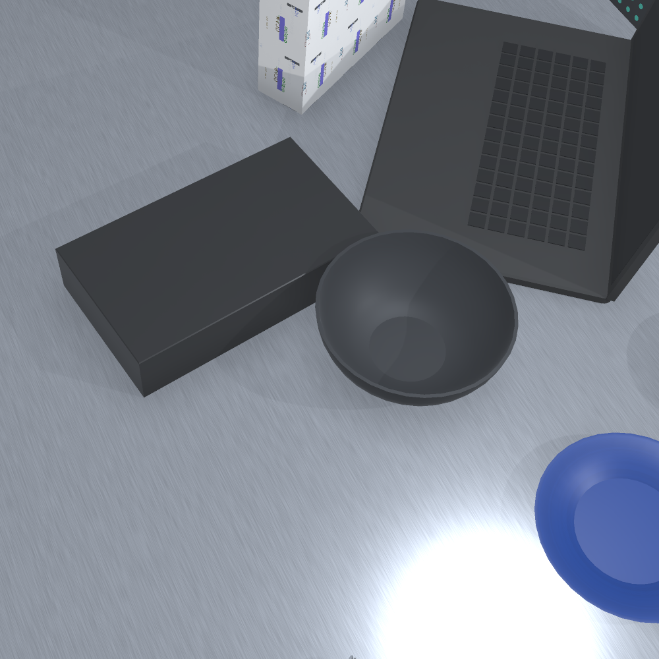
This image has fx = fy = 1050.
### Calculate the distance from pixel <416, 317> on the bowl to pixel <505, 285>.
Roughly 9 centimeters.

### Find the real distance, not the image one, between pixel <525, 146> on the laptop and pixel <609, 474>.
Roughly 35.5 centimeters.

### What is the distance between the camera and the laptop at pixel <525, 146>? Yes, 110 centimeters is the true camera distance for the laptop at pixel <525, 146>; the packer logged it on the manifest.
110 centimeters.

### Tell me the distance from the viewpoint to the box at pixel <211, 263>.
Roughly 93.4 centimeters.

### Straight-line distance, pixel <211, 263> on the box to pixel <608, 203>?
Roughly 41.5 centimeters.

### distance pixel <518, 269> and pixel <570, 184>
Roughly 12.9 centimeters.

